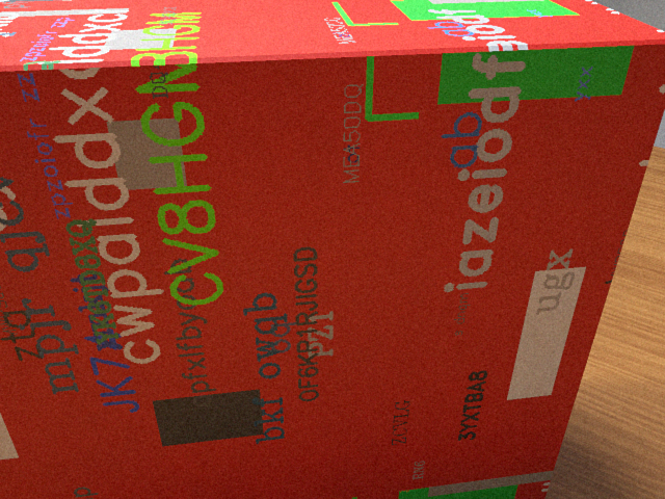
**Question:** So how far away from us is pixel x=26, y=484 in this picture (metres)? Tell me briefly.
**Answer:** 0.17 metres from the camera.

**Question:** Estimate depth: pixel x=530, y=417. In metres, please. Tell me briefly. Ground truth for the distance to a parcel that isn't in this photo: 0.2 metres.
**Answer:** Roughly 0.19 metres.

